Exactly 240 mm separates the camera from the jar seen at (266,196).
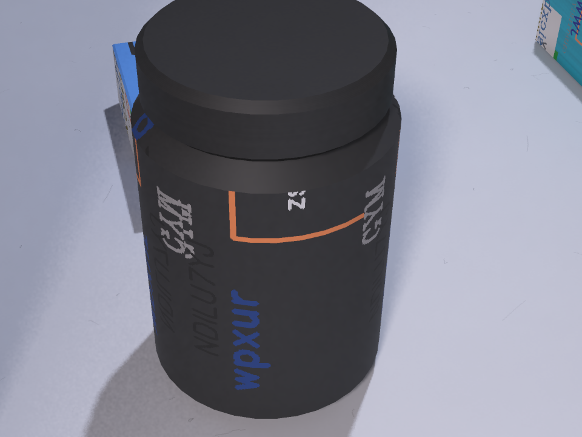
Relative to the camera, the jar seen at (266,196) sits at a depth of 240 mm.
